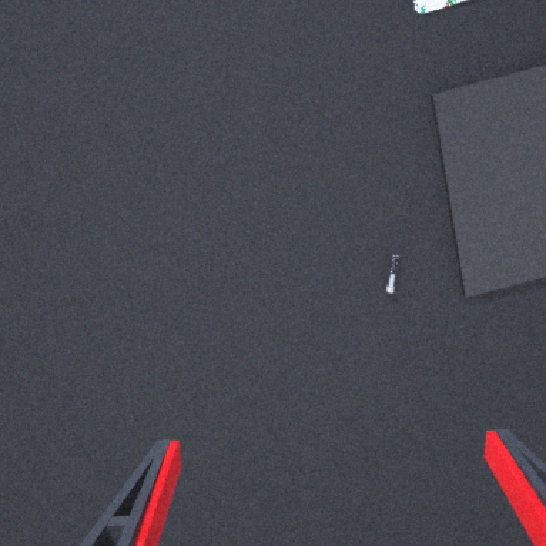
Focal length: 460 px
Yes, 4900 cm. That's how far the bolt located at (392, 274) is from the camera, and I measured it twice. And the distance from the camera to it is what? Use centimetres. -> It looks closer to 22.4 cm, so I'd double-check that 4900 cm.
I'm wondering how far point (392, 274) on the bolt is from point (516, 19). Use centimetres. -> 12.6 cm
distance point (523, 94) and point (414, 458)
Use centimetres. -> 20.1 cm
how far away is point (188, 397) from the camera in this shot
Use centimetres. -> 25.2 cm
